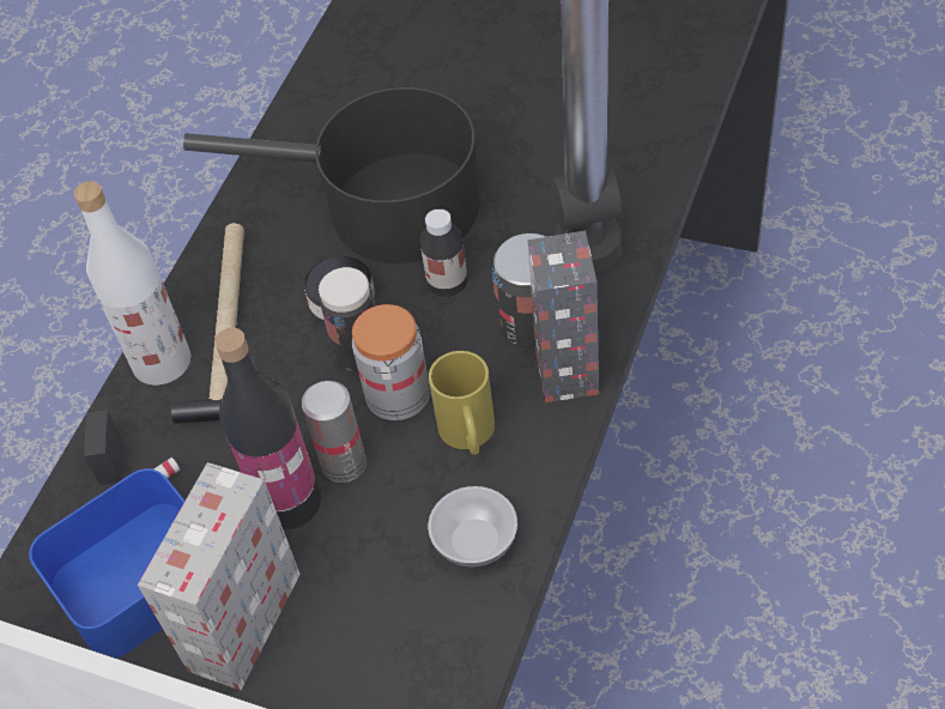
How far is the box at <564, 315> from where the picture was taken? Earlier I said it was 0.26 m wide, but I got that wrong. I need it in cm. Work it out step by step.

Physical span ≈ 6.9 cm
Edges: (533, 319), (596, 314)
Span in pixels = √((596 − 533)² + (319 − 314)²) = 63 px
Focal length ≈ 1430 px
Distance = focal length × physical span ÷ span in pixels = 1430 × 6.9 ÷ 63 = 156.6 cm
